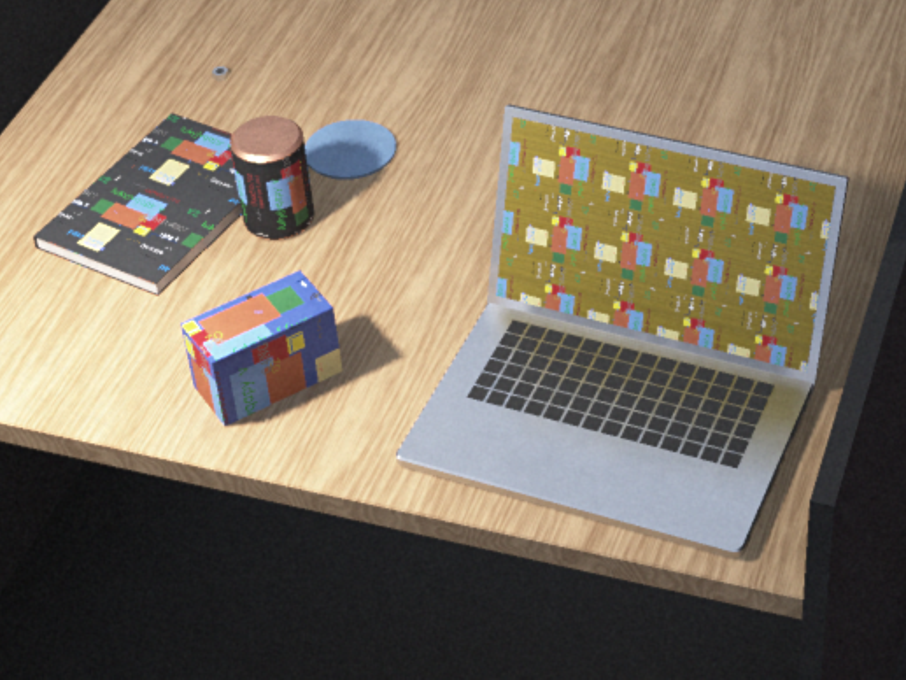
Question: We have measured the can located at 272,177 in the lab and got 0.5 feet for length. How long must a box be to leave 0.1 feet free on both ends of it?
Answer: 0.7 feet

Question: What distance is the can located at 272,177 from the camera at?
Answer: 8.2 feet

